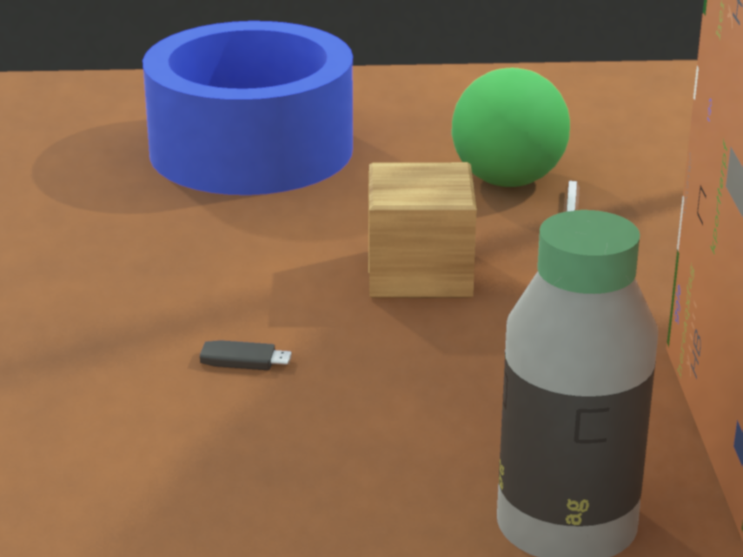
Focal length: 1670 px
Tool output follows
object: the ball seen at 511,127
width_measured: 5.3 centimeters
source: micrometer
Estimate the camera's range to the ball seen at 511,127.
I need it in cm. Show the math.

Actual size ≈ 5.3 cm, as given
Opposite edges: (452, 127), (569, 127)
Size in pixels = 569 - 452 = 117 px
Distance = focal length × actual size / size in pixels = 1670 × 5.3 / 117 = 75.6 cm
